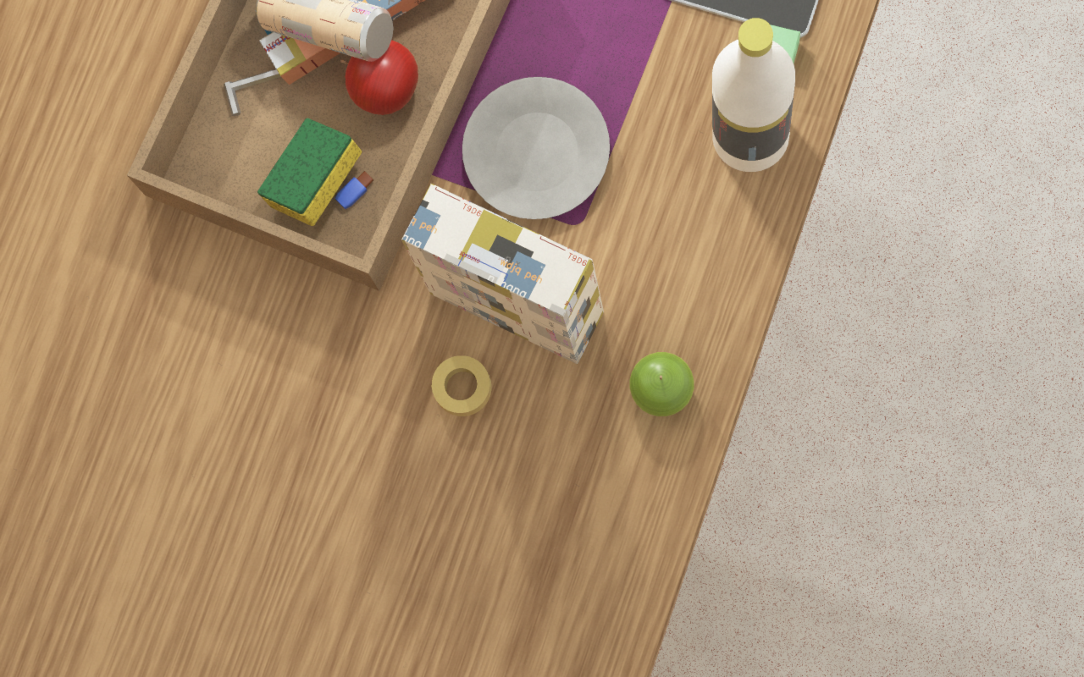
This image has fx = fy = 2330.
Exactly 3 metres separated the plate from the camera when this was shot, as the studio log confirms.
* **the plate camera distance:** 3 metres
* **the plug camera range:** 3 metres
